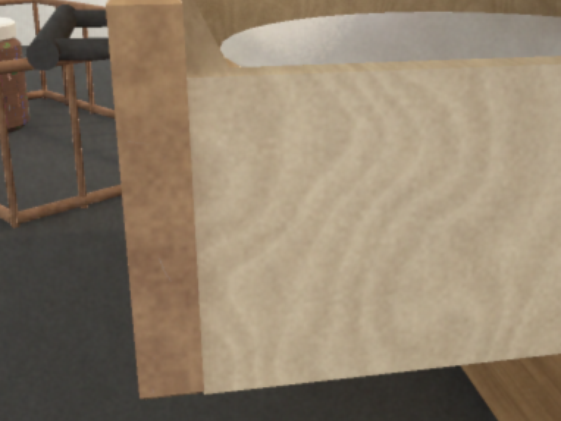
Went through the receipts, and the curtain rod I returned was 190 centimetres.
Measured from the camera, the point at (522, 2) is 58 centimetres away.
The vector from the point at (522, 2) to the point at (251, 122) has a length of 49 centimetres.
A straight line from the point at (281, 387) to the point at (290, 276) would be 21 centimetres long.
